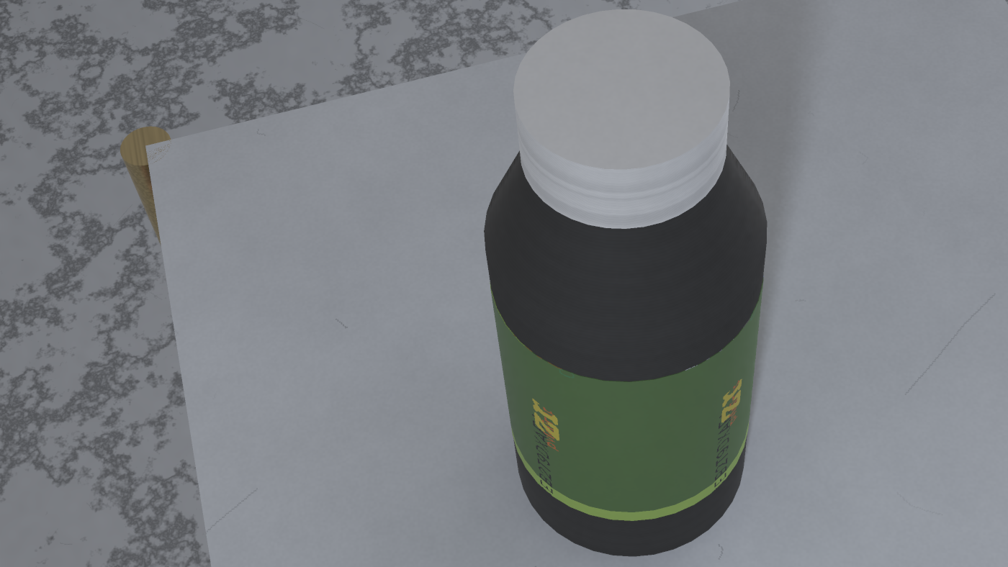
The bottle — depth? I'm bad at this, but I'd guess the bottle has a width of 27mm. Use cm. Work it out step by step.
Real span ≈ 4.2 cm
Edges: (488, 270), (761, 294)
Span in the image = √((761 - 488)² + (294 - 270)²) = 274 px
Focal length ≈ 1530 px
Distance = focal length · real span / span in the image = 1530 · 4.2 / 274 = 23.5 cm
